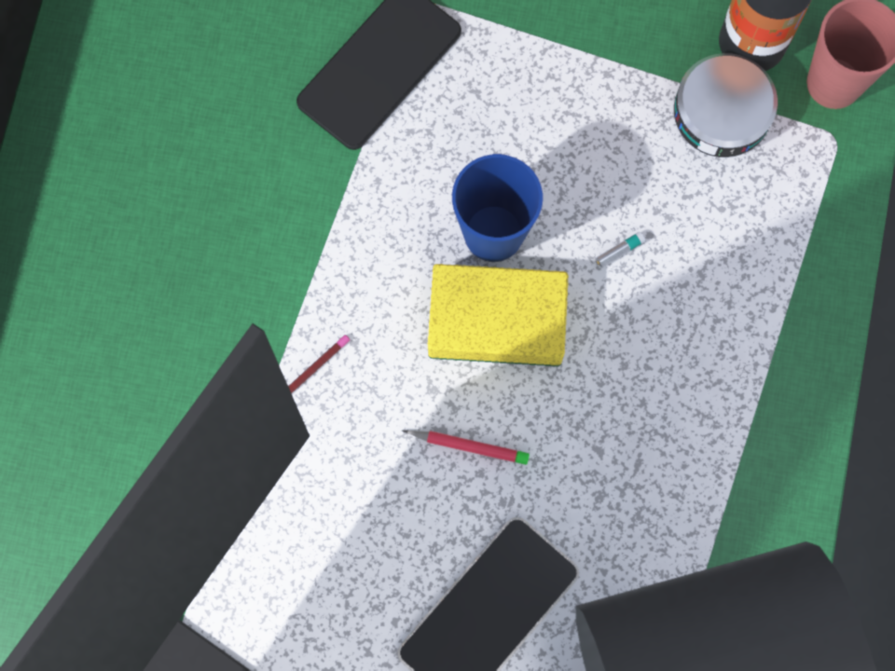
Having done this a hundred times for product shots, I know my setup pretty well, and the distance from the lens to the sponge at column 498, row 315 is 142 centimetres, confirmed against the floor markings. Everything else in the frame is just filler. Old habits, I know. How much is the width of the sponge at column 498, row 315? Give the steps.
Depth = 142.0 cm (given)
Endpoints: (495, 361), (501, 268)
Size in the image = √((501 − 495)² + (361 − 268)²) = 93 px
Focal length ≈ 1720 px
Physical size = depth × size in the image ÷ focal length = 142.0 × 93 ÷ 1720 = 7.7 cm
